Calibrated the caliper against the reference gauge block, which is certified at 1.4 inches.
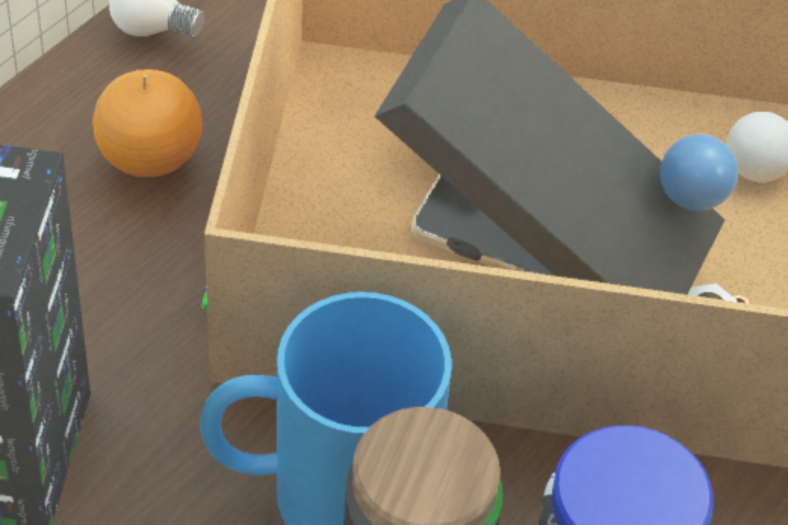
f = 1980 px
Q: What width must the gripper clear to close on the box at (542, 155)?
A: about 3.3 inches
